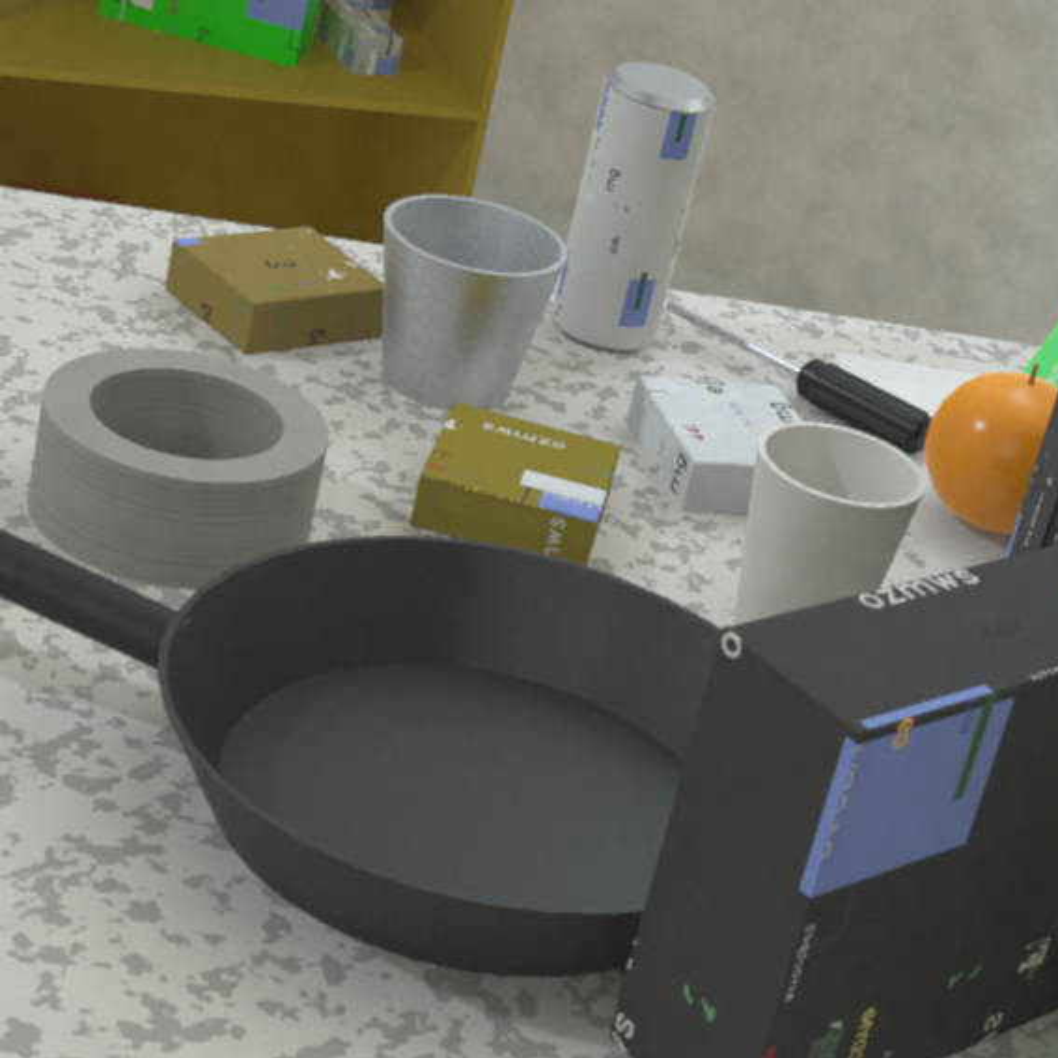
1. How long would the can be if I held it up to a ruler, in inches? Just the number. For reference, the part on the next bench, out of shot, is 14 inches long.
5.5
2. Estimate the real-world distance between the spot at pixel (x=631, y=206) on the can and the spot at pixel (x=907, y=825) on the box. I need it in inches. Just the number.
22.3
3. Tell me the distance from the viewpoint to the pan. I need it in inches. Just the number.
42.5
